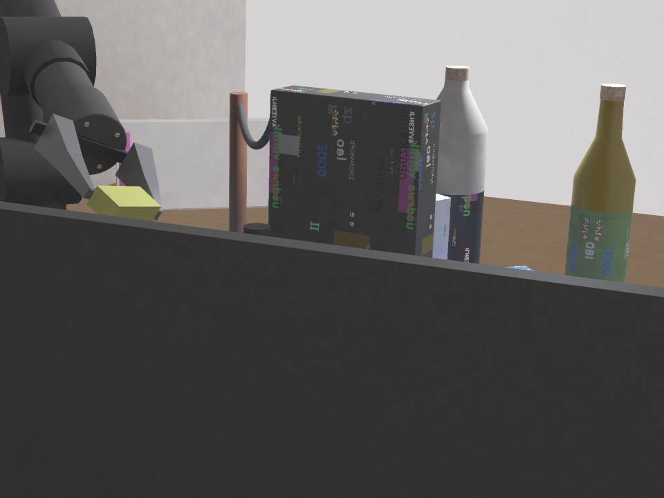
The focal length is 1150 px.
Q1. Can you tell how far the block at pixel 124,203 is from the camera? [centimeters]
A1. 102.2cm

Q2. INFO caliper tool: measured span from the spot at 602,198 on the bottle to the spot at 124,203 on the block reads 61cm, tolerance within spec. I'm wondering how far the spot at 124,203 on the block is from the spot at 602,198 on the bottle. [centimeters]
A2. 61cm

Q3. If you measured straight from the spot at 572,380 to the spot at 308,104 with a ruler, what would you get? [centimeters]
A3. 59.8cm

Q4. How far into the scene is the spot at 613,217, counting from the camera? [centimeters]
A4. 133.8cm

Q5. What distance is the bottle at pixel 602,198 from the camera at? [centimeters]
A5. 133.2cm

